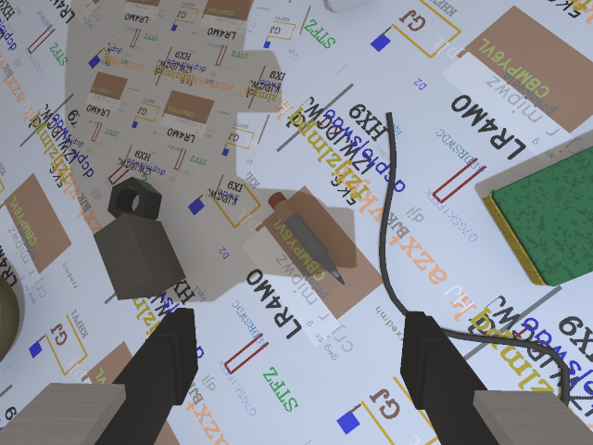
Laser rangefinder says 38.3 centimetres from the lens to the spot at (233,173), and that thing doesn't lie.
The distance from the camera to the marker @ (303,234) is 33.2 centimetres.
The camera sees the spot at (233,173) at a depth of 38.3 centimetres.
